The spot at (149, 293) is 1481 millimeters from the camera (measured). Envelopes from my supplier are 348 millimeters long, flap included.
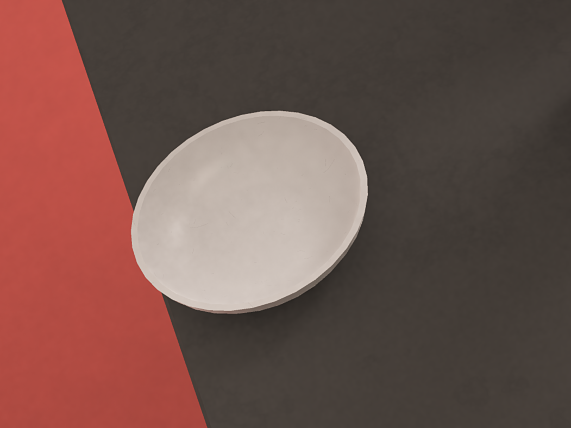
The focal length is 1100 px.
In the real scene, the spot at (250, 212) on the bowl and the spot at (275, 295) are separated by 69 millimeters, point to point.
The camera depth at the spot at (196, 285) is 489 millimeters.
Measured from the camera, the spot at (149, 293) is 1481 millimeters away.
